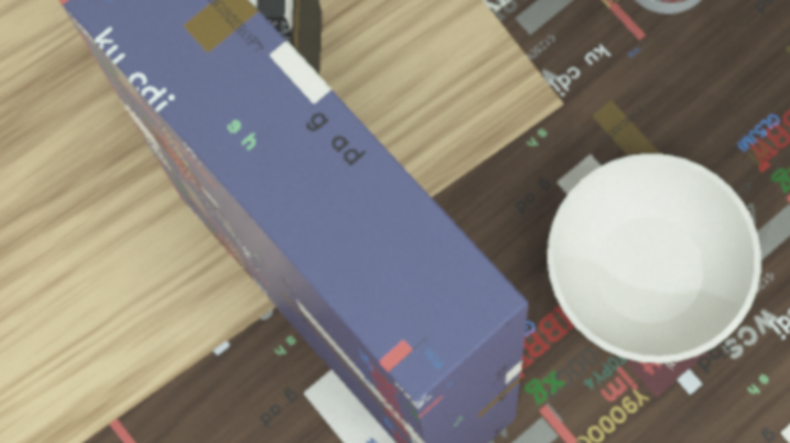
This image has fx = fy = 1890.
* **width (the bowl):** 0.108 meters
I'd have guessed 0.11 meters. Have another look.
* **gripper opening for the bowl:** 0.108 meters
